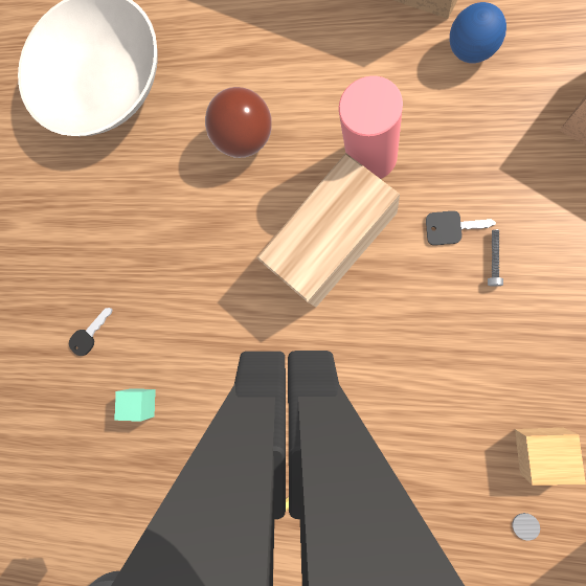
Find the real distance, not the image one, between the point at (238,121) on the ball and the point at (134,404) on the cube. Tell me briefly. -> Somewhere around 24.8 centimeters.
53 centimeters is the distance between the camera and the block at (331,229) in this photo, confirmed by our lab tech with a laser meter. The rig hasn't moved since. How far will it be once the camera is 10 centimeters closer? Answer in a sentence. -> Going by the figure you gave, it's 43 centimeters.
